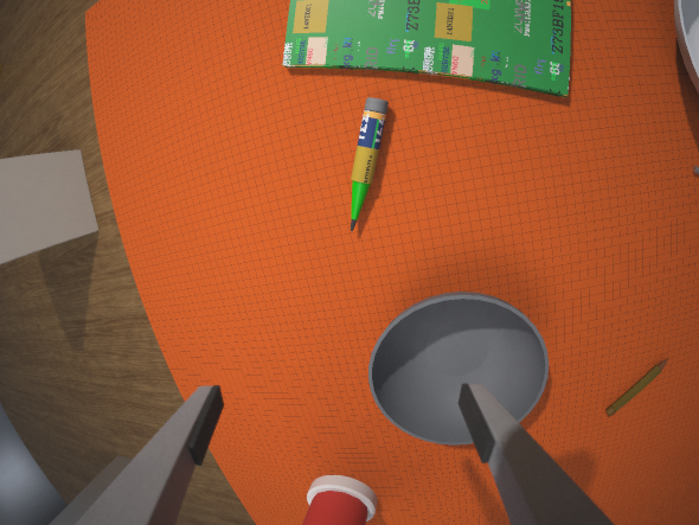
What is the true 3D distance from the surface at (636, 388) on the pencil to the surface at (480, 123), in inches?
11.9 inches.
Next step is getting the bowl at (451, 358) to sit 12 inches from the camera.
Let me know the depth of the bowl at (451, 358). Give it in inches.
12.4 inches.
